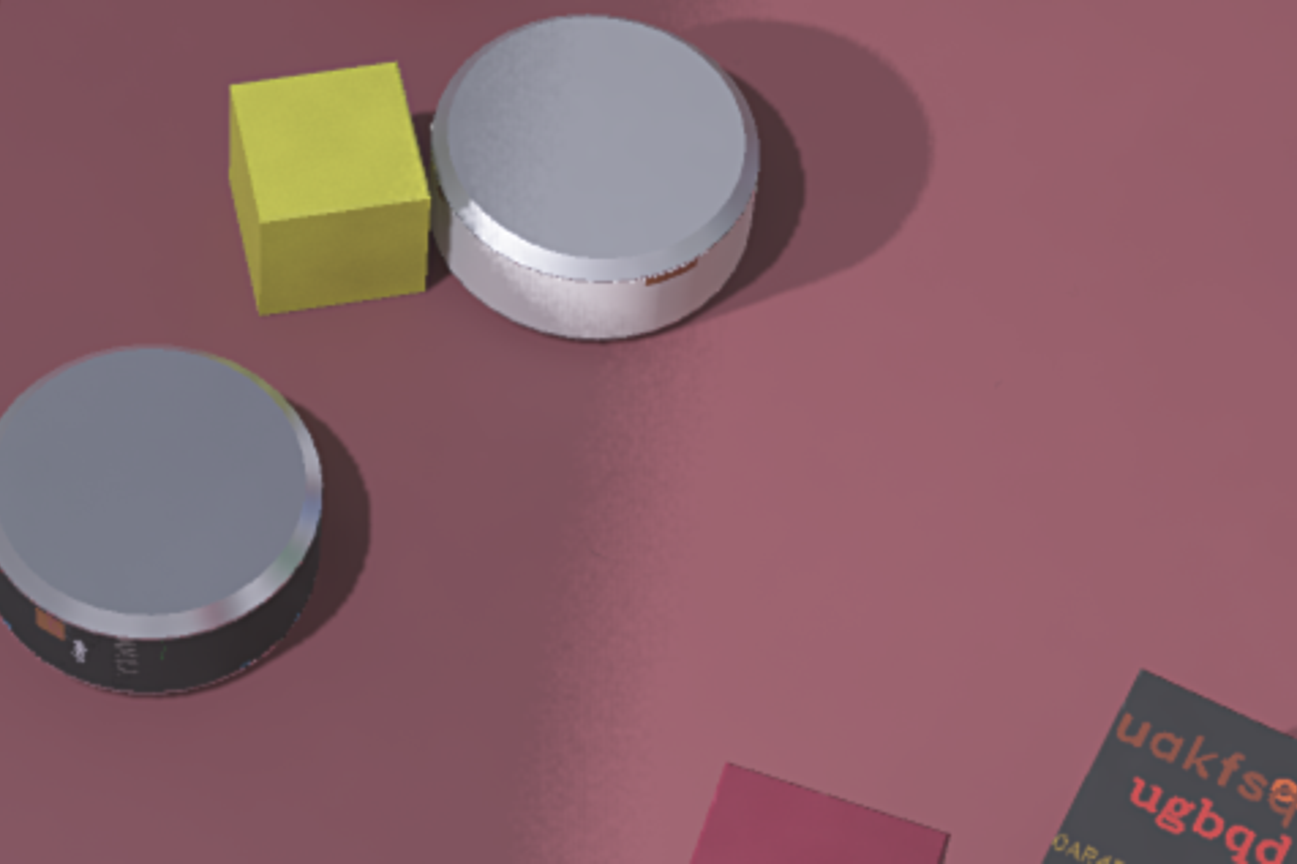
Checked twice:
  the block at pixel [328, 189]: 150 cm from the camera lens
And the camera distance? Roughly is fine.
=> 150 cm
